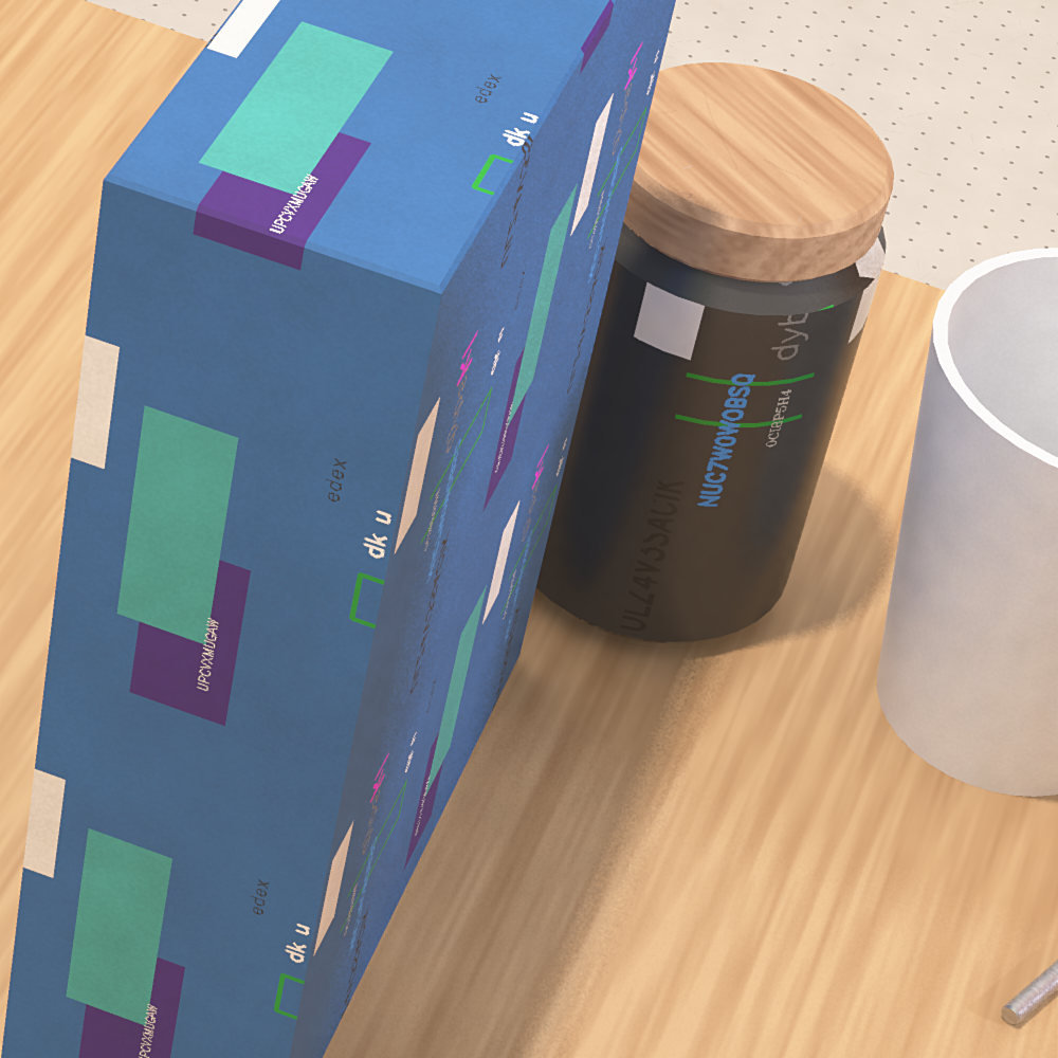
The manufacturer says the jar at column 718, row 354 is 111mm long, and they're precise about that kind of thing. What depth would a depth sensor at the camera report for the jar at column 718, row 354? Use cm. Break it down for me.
Physical size ≈ 11.1 cm, as given
Endpoints: (658, 641), (792, 76)
Size in the image = √((792 - 658)² + (641 - 76)²) = 581 px
Focal length ≈ 3470 px
Distance from the camera = focal length × physical size / size in the image = 3470 × 11.1 / 581 = 66.3 cm
